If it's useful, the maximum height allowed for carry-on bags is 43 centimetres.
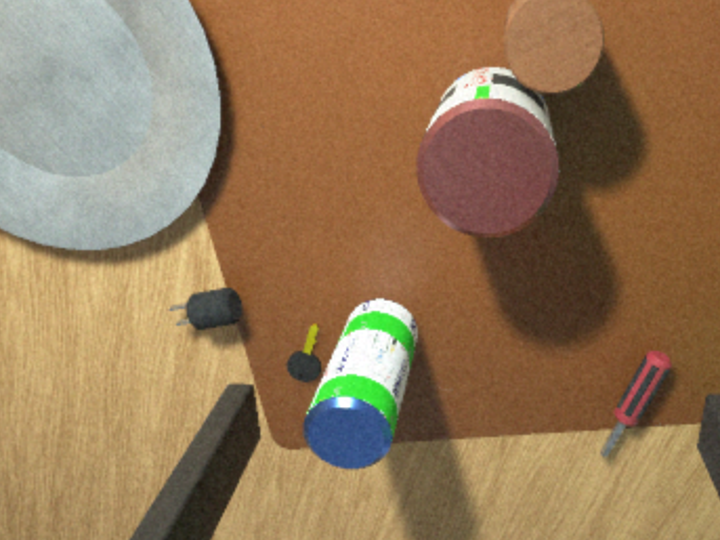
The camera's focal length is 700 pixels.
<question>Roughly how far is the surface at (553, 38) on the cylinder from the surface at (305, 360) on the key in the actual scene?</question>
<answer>roughly 31 centimetres</answer>
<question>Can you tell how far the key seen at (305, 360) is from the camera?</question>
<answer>roughly 55.4 centimetres</answer>
